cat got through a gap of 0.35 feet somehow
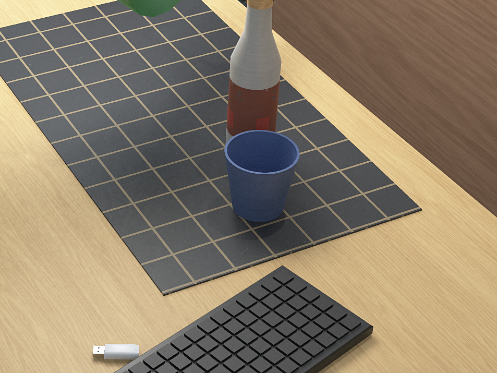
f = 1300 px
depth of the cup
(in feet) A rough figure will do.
5 feet

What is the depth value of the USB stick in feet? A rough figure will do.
4 feet

